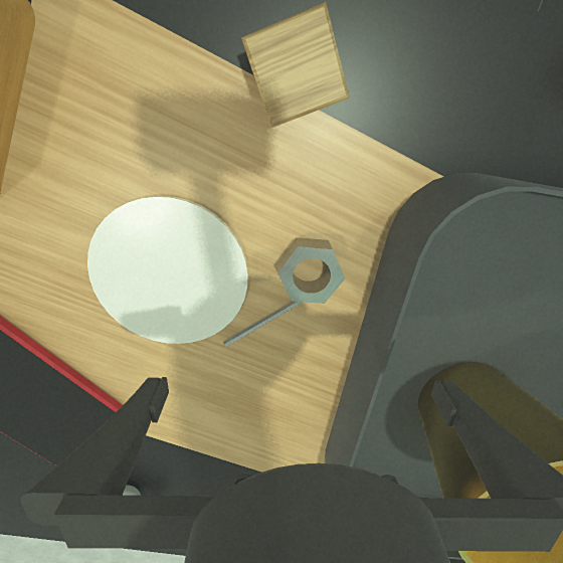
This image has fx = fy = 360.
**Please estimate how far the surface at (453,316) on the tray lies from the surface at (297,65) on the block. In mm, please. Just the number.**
168

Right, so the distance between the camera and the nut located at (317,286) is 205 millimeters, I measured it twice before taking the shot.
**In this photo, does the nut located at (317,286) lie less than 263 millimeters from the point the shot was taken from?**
yes

